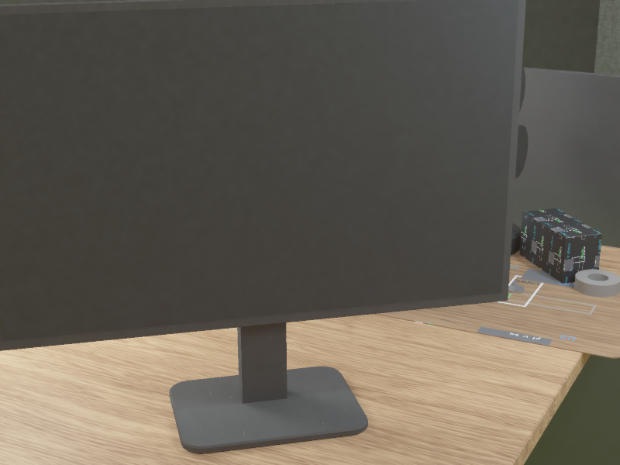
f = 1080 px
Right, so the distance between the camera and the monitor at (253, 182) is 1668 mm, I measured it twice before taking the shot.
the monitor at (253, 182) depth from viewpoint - 1668 mm
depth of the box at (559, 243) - 2329 mm
